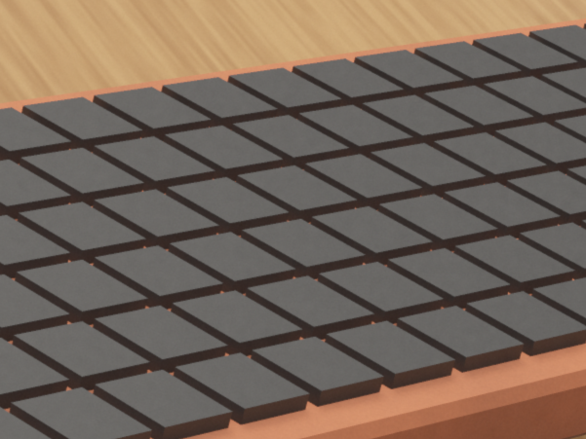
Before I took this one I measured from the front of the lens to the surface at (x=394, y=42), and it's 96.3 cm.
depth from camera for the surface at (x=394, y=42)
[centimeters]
96.3 cm
